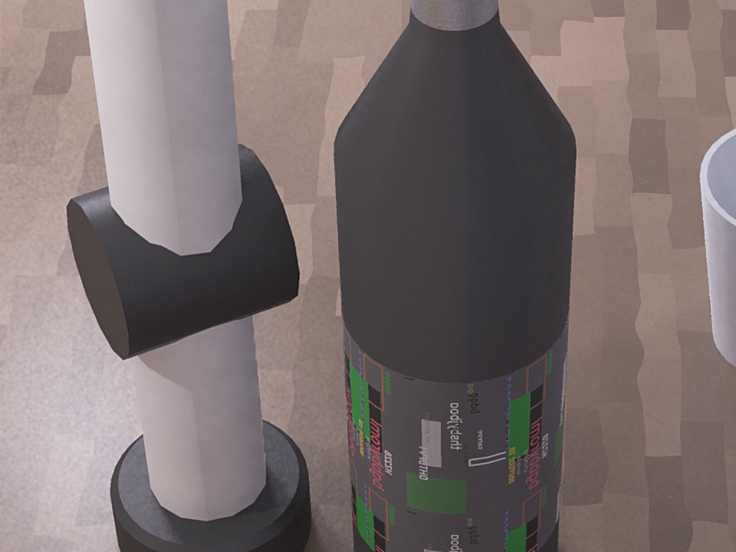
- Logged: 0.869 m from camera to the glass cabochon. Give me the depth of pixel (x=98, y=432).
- 1.003 m
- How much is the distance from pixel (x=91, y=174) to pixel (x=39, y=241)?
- 0.056 m
